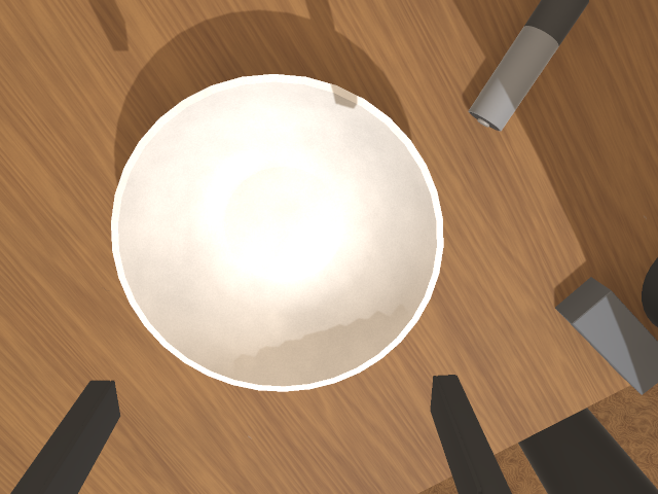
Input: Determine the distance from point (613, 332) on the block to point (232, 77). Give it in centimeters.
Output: 23.4cm
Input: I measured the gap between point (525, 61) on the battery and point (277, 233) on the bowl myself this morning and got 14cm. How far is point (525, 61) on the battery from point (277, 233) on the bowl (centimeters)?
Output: 14cm
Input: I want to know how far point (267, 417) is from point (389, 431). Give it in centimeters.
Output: 7.3cm
